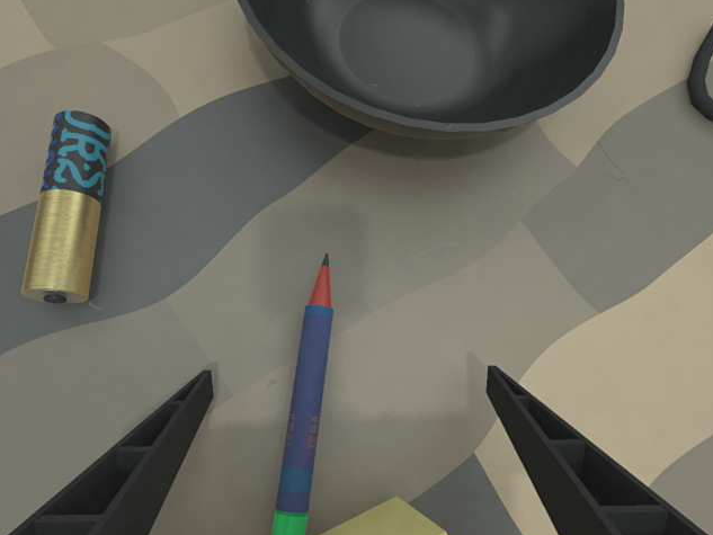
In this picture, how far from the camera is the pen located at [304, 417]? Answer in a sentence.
It's about 143 millimeters away.
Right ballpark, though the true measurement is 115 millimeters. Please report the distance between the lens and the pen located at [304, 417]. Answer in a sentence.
The depth is 115 millimeters.
